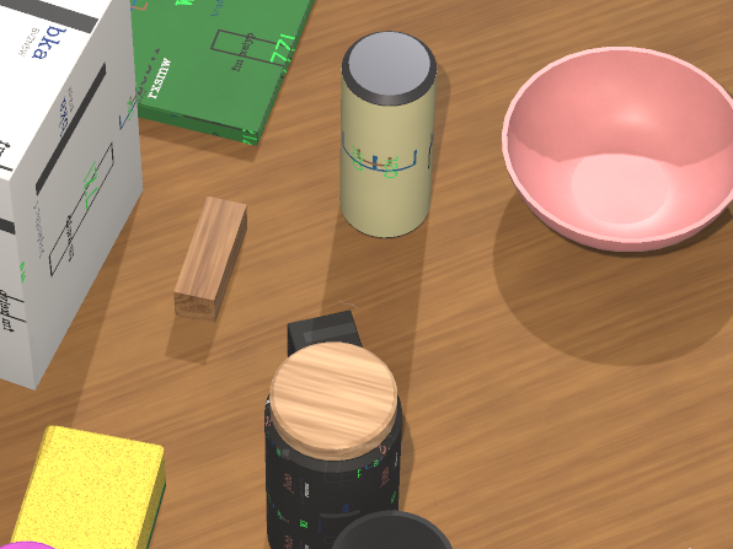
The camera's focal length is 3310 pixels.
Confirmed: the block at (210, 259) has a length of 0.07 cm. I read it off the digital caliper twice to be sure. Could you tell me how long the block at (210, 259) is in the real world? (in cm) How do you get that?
0.07 cm can't be right, so I'll go by the picture.
Distance ≈ 190.5 cm
Endpoints: (190, 317), (230, 201)
Span in pixels = √((230 - 190)² + (317 - 201)²) = 123 px
Real span = distance · span in pixels / focal length = 190.5 · 123 / 3310 = 7.1 cm
